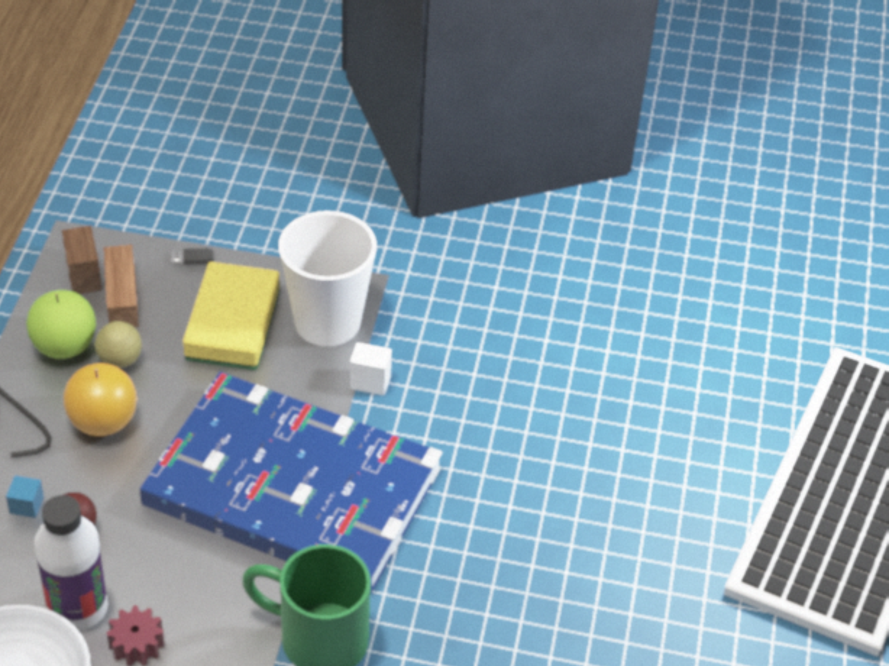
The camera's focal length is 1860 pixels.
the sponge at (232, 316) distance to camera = 1.73 meters.
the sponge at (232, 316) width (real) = 0.07 meters.
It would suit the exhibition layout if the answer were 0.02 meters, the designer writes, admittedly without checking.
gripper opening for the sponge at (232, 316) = 0.07 meters.
